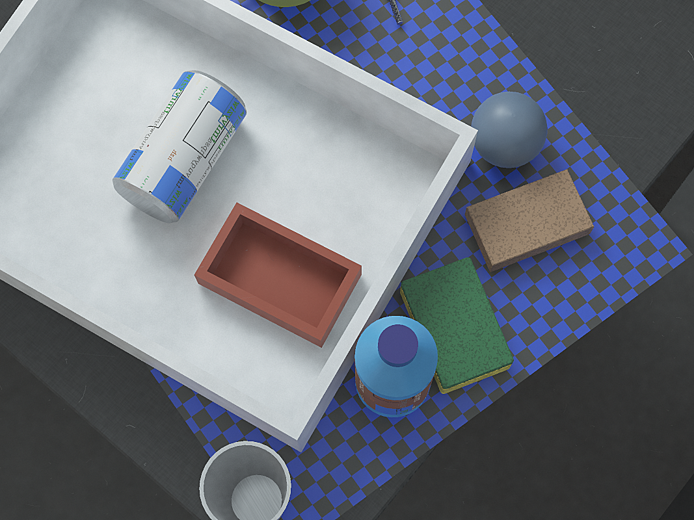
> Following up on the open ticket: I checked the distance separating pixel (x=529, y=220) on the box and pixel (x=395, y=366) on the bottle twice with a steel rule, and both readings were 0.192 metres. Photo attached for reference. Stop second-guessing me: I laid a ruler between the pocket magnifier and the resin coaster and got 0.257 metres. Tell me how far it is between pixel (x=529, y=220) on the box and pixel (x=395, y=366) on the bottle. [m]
It comes to 0.192 metres.
